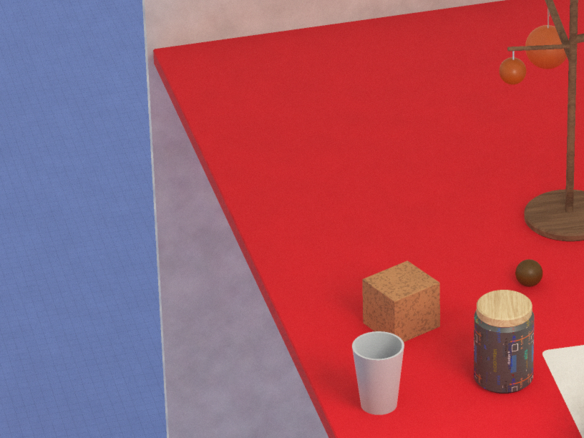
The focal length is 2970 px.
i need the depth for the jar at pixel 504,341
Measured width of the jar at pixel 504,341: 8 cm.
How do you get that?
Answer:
Real span = 8.0 cm (as stated)
Edge pixels: (474, 341), (533, 341)
Span in the image = 533 - 474 = 59 px
Distance from the camera = focal length * real span / span in the image = 2970 * 8.0 / 59 = 402.7 cm
